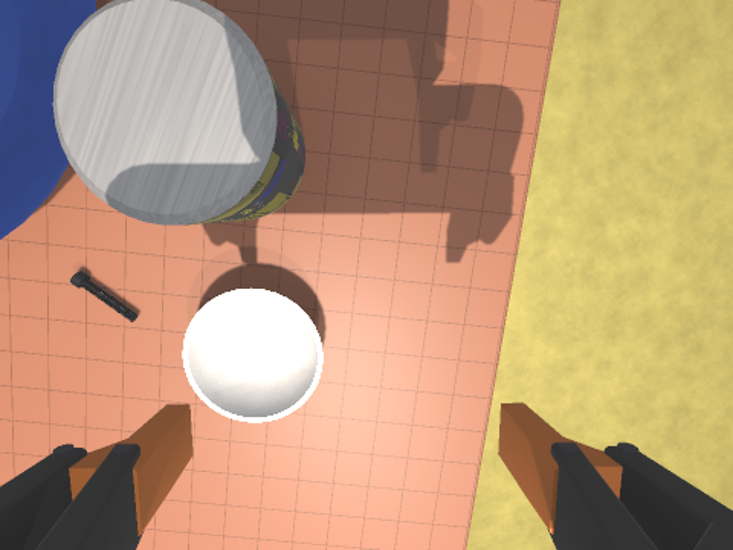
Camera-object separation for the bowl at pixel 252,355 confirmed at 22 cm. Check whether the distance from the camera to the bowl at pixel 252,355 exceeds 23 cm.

no

